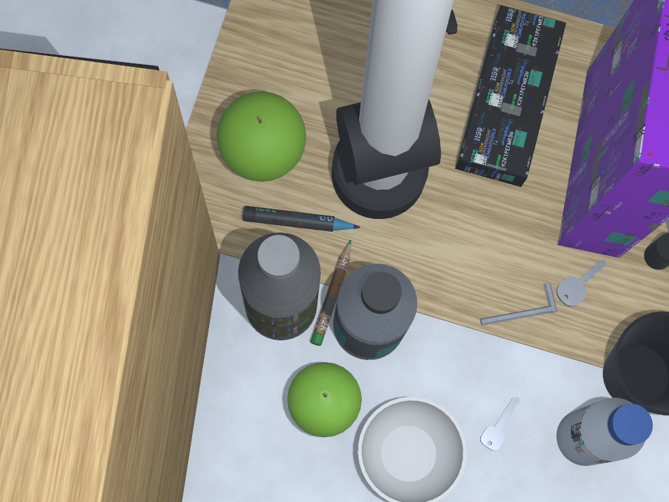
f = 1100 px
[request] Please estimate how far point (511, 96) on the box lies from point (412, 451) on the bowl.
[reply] 12.9 inches
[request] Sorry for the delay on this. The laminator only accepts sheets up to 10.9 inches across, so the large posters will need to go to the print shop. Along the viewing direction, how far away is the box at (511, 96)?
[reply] 39.2 inches
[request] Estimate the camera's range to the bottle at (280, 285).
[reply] 31.9 inches
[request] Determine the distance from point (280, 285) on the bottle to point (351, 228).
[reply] 7.3 inches
